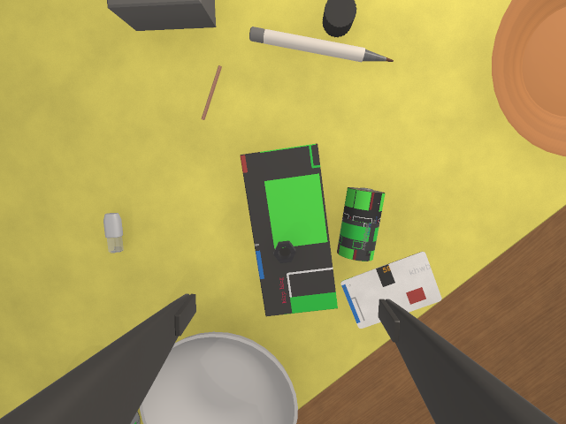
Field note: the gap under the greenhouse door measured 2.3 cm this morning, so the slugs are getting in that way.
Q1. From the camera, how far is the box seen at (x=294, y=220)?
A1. 26.4 cm

